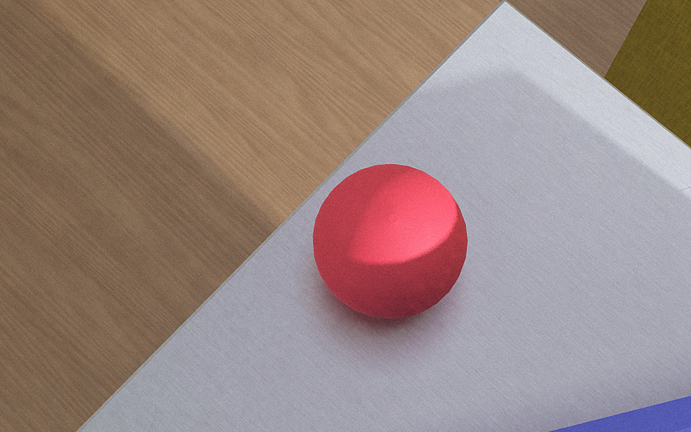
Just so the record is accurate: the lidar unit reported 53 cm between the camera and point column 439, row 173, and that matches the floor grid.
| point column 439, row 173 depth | 53 cm. |
